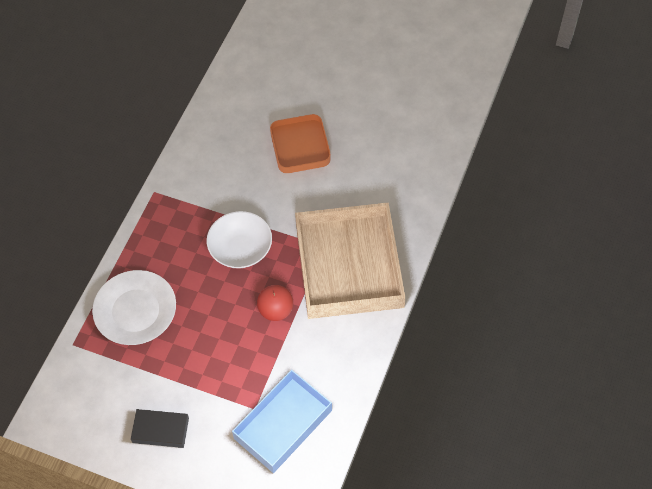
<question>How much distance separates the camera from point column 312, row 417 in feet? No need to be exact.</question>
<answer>Point column 312, row 417 has a depth from the camera of 8 ft.</answer>
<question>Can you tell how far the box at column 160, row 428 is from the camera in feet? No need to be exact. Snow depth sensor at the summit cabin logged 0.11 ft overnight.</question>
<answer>The z-distance from the camera to the box at column 160, row 428 is 7 ft.</answer>
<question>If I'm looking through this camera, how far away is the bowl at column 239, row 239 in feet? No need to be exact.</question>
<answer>The bowl at column 239, row 239 has a depth from the camera of 8 ft.</answer>
